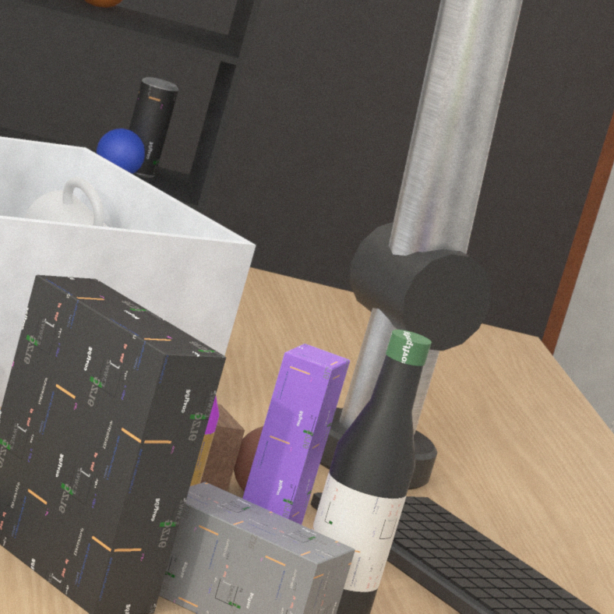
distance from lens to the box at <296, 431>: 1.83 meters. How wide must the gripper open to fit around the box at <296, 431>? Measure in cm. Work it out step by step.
Distance from the camera = 183.0 cm (given)
Edge pixels: (265, 423), (326, 441)
Size in the image = sqrt((326 - 265)^2 + (441 - 423)^2) = 64 px
Focal length: about 2450 px
Actual size = distance from the camera * size in the image / focal length = 183.0 * 64 / 2450 = 4.8 cm
